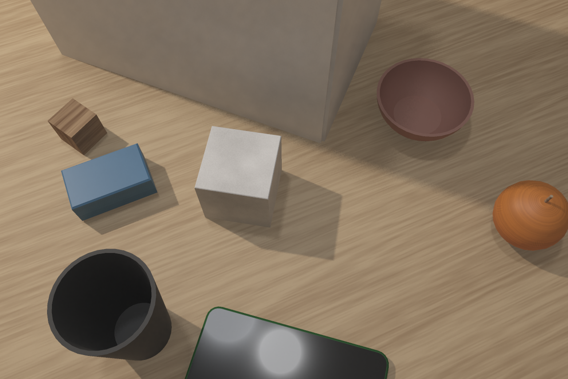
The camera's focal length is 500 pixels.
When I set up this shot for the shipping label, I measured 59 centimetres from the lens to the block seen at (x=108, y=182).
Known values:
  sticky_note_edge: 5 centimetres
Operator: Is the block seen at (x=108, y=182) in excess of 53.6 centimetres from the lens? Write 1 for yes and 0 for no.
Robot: 1
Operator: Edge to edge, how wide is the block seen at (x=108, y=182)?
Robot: ~6.4 centimetres
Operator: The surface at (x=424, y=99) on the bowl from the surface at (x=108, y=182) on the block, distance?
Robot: ~42.6 centimetres
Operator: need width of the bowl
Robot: ~12 centimetres
